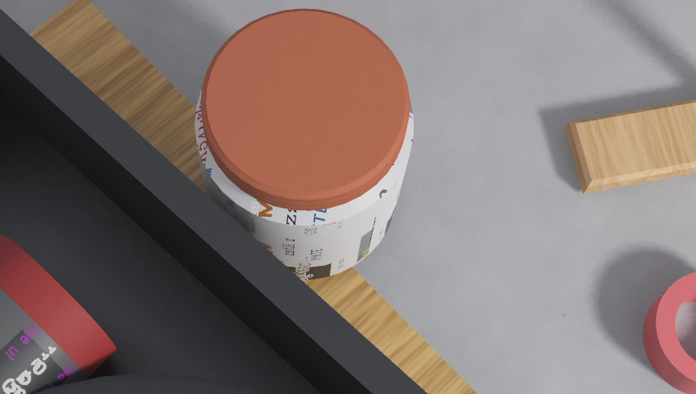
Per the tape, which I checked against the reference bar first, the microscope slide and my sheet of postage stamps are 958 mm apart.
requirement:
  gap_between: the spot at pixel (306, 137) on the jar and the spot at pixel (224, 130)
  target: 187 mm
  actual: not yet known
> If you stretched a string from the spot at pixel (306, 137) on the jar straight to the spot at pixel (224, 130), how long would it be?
Taking depth into account, the spot at pixel (306, 137) on the jar and the spot at pixel (224, 130) are 28 mm apart.
